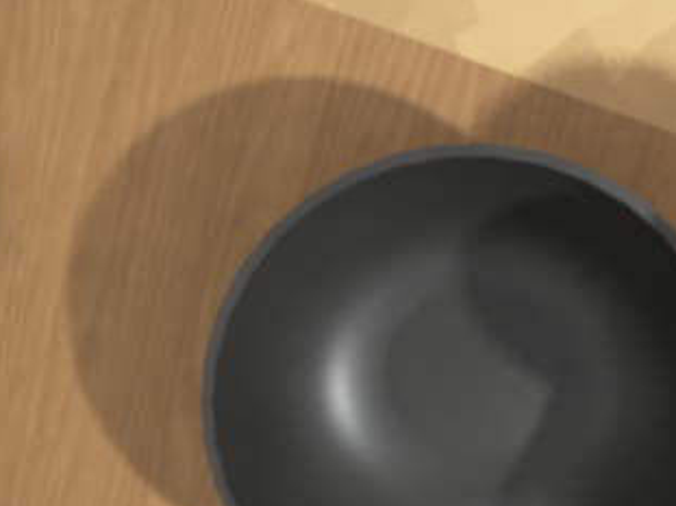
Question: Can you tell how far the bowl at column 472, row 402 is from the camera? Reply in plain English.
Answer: Along the camera's viewing axis, the bowl at column 472, row 402 is 24.8 centimeters out.

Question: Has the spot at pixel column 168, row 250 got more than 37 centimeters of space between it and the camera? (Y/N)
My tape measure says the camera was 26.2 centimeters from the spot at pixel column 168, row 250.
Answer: N

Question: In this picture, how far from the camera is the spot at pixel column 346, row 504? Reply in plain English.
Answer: The range from the camera to the spot at pixel column 346, row 504 is 24.3 centimeters.

